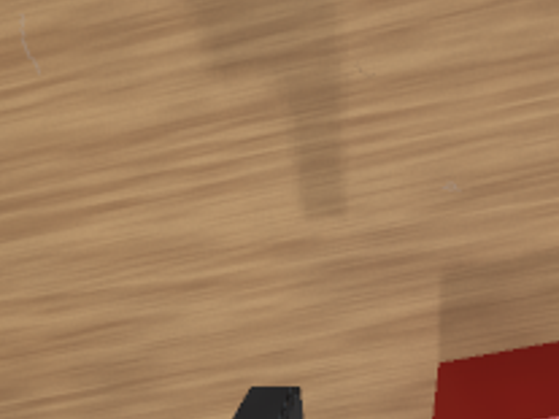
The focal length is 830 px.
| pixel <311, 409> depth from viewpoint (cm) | 20.1 |
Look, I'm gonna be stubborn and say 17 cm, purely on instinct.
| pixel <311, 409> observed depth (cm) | 20.1 |
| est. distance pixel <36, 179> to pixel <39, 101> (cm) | 1.7 |
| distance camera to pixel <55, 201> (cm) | 19.6 |
